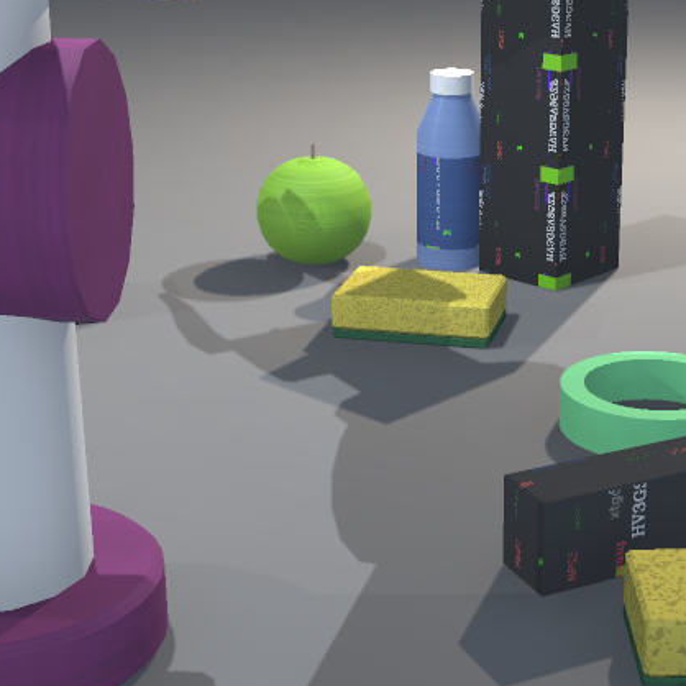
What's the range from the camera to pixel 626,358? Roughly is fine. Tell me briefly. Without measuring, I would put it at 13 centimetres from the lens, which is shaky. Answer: The distance from the camera to pixel 626,358 is 89 centimetres.
